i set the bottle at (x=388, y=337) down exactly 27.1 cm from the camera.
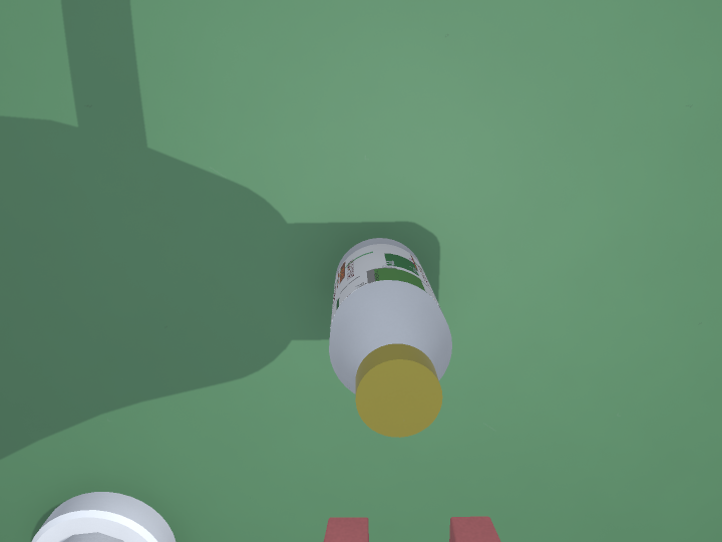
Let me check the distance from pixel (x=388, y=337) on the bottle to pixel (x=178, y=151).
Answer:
22.9 cm
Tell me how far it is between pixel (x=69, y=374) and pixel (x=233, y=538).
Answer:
20.6 cm
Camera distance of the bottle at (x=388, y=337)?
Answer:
27.1 cm
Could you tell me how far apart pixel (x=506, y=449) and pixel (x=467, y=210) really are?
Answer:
21.5 cm
